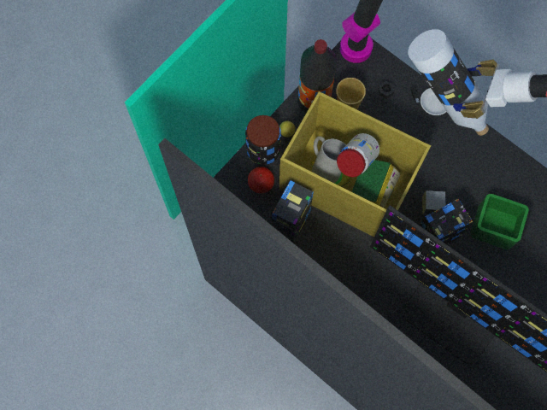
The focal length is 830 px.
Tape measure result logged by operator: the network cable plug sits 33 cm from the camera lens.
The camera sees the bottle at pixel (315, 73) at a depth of 201 cm.
